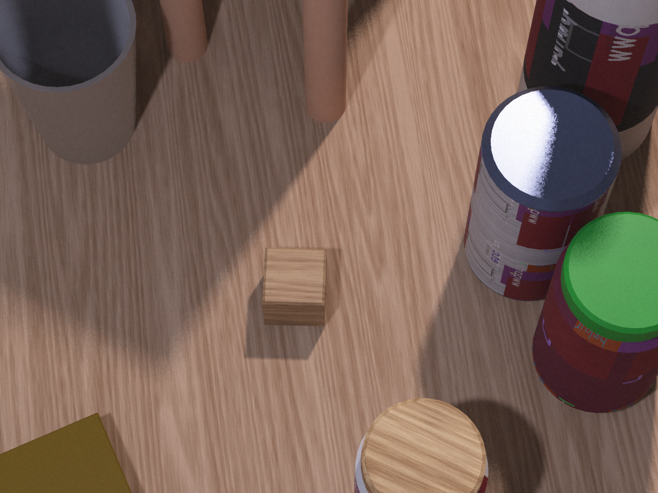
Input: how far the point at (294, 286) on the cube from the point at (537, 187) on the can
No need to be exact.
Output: 15 centimeters.
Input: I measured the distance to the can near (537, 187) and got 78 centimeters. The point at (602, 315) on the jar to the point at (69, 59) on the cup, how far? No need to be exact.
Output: 33 centimeters.
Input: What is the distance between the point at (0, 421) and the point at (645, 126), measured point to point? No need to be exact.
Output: 37 centimeters.
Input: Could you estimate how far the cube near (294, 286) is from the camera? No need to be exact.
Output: 86 centimeters.
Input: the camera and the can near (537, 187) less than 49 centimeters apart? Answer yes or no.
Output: No.
